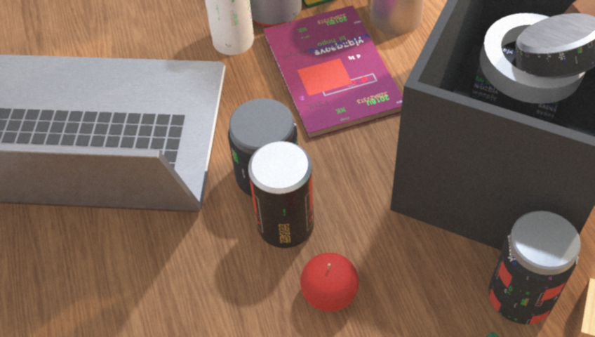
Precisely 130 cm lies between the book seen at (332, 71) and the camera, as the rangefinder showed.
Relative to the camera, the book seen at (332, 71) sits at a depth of 130 cm.
